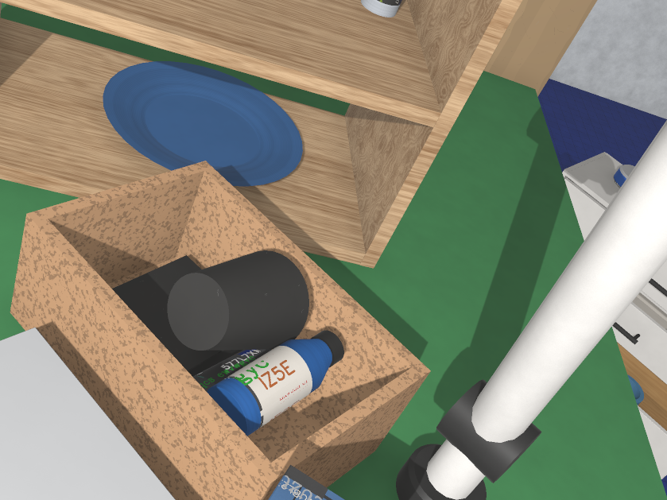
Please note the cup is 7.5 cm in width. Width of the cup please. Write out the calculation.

Physical span ≈ 7.5 cm (given)
There's nothing to calculate: the width is 7.5 cm.
